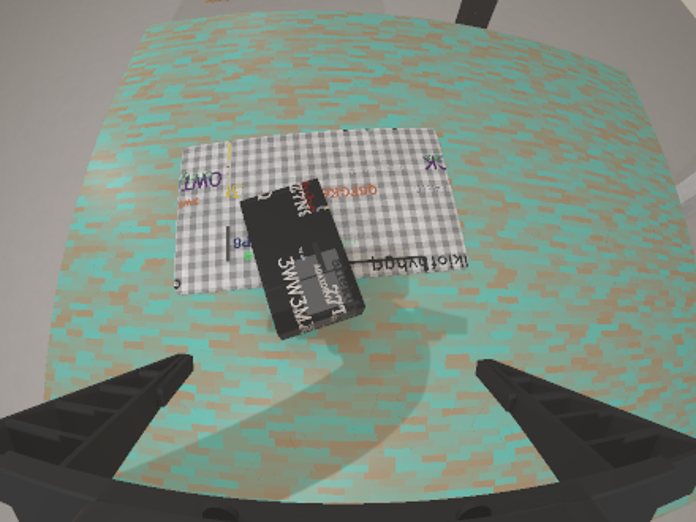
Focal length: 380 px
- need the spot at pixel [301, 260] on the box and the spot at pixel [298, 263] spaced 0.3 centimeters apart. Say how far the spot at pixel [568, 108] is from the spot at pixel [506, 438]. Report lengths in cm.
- About 56.1 centimeters.
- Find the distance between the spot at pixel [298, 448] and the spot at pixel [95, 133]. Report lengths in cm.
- About 176 centimeters.
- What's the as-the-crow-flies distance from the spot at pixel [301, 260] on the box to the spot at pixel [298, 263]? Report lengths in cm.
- About 0.5 centimeters.
